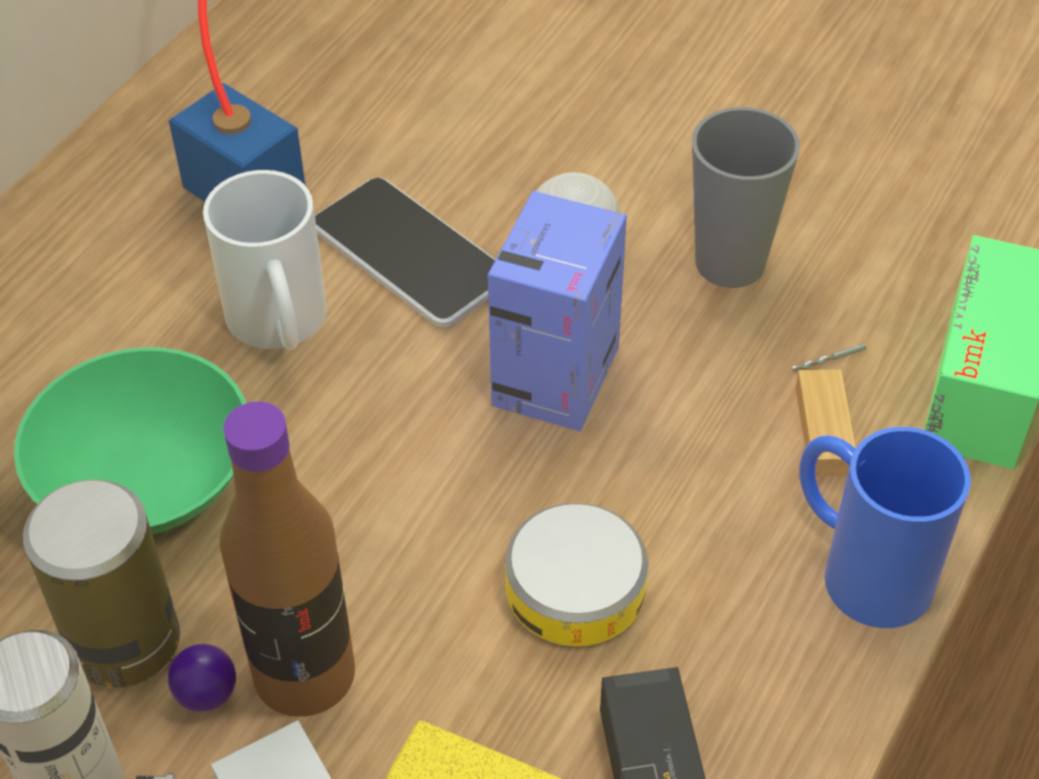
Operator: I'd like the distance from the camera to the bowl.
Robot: 110.1 cm
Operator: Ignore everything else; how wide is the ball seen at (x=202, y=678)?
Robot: 3.8 cm
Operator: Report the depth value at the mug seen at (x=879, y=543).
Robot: 94.8 cm
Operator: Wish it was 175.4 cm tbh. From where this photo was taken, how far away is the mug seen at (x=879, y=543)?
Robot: 94.8 cm
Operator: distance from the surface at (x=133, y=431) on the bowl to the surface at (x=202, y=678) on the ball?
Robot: 21.6 cm
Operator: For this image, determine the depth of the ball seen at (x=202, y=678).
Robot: 94.8 cm
